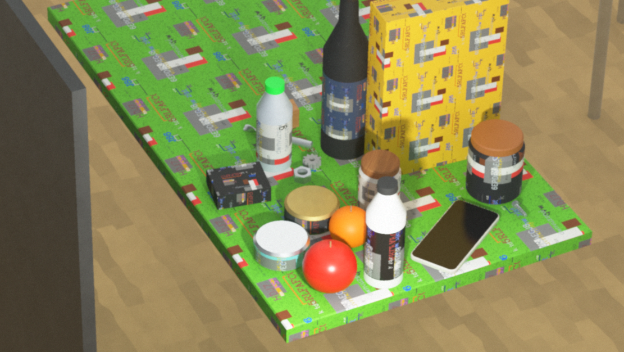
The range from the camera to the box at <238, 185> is 4.06 metres.
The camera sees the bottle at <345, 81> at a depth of 4.07 metres.
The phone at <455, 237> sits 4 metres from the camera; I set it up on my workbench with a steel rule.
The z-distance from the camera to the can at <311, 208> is 4 metres.
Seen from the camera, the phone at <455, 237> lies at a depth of 4 metres.
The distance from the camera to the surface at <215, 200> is 4.05 metres.
